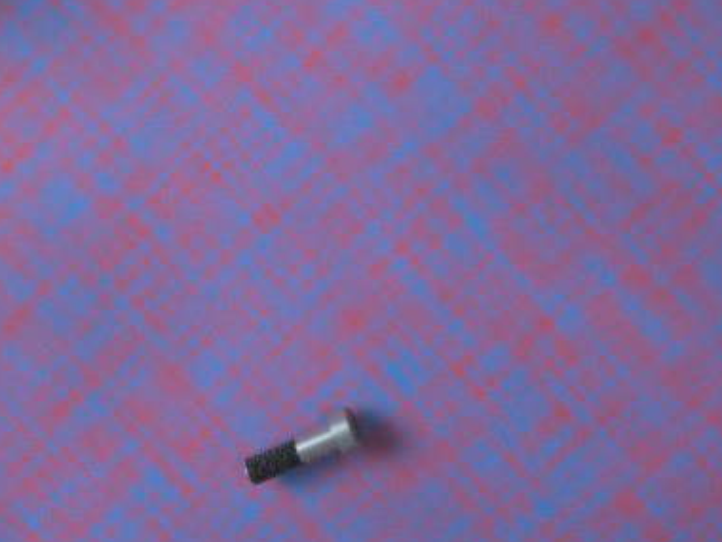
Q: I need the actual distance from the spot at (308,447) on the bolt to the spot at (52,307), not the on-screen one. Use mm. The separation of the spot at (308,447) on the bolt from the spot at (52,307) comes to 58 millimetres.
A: 58 millimetres
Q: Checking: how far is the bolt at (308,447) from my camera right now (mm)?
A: 168 millimetres
